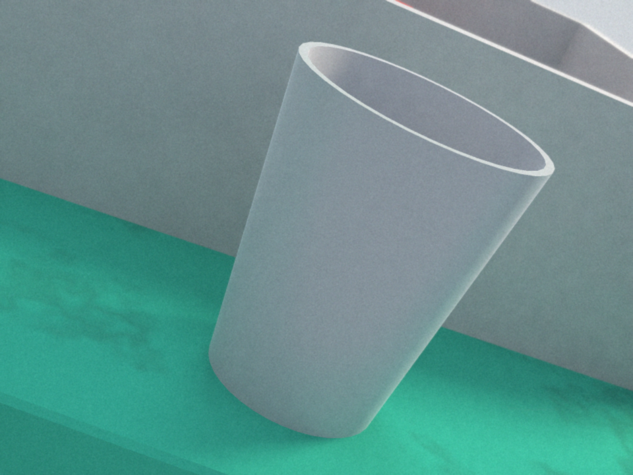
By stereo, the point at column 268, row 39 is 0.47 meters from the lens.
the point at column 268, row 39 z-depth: 0.47 meters.
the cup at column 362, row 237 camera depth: 0.356 meters.
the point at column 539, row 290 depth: 0.545 meters.
